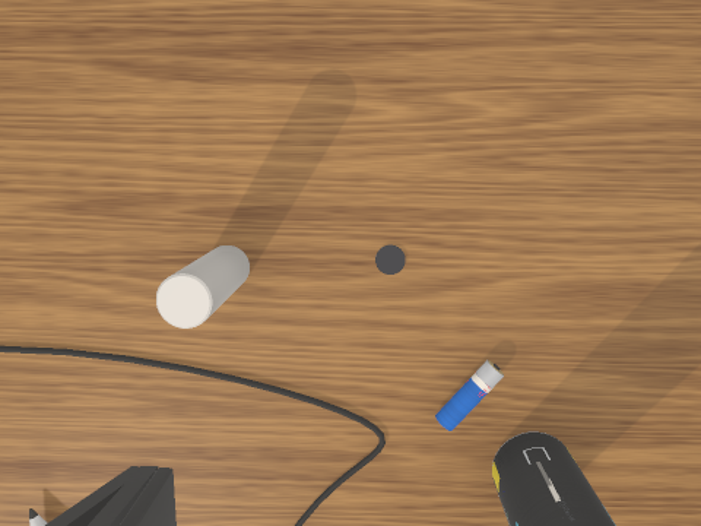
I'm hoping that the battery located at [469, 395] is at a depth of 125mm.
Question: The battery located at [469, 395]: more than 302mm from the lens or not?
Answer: yes

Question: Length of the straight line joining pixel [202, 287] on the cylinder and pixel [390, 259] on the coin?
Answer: 128mm

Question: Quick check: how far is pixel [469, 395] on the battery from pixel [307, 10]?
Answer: 252mm

